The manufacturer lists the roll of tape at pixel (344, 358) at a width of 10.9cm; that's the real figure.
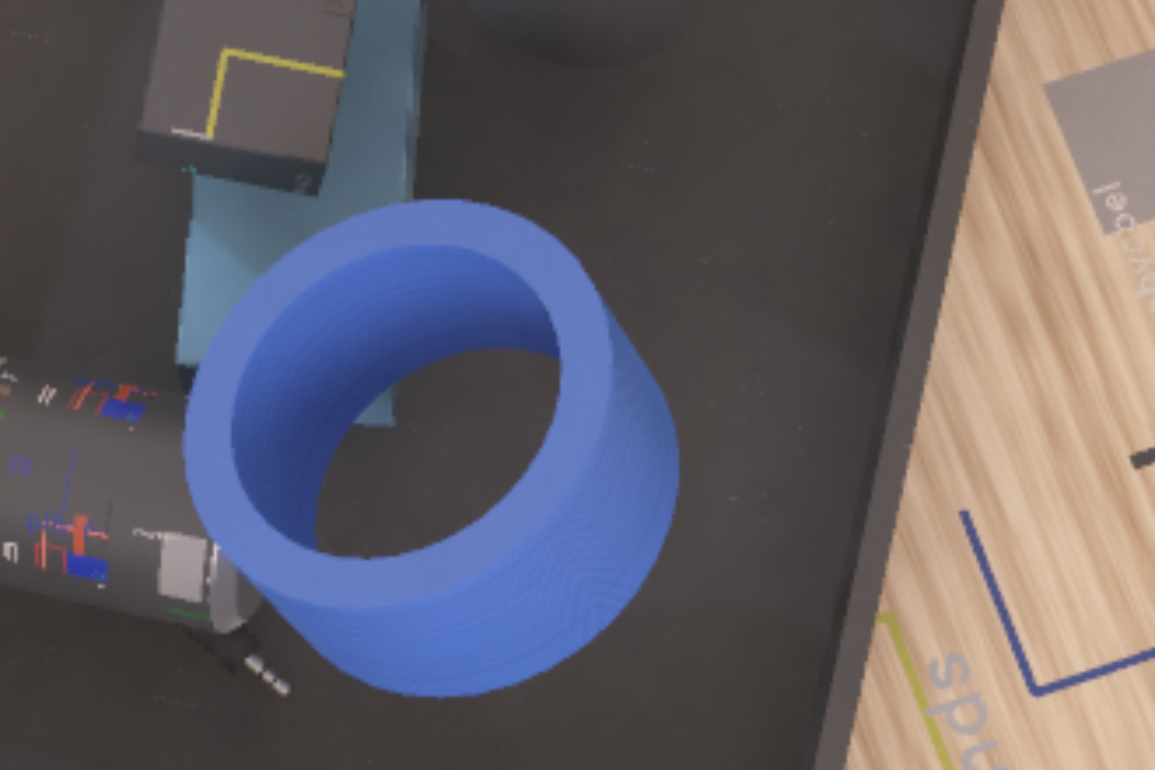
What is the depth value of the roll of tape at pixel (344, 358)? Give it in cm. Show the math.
Actual size ~ 10.9 cm (as stated)
Endpoints: (270, 268), (605, 625)
Size in the image = sqrt((605 - 270)**2 + (625 - 268)**2) = 490 px
Focal length ~ 3380 px
Depth = focal length * actual size / size in the image = 3380 * 10.9 / 490 = 75.2 cm
